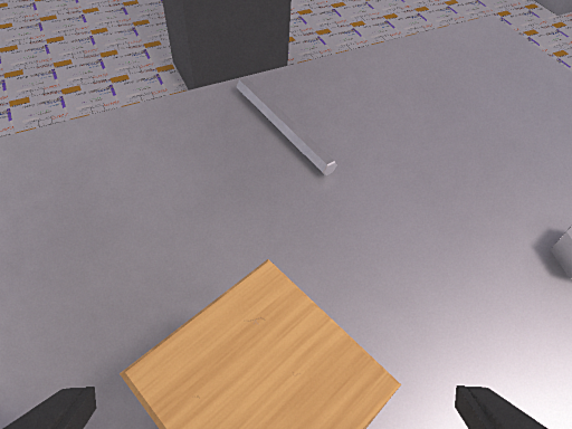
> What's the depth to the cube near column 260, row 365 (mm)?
111 mm
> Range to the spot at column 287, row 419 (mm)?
104 mm
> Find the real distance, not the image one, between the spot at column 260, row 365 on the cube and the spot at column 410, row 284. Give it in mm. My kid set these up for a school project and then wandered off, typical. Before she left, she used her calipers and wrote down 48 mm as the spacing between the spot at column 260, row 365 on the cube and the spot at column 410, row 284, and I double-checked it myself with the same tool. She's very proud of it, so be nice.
48 mm
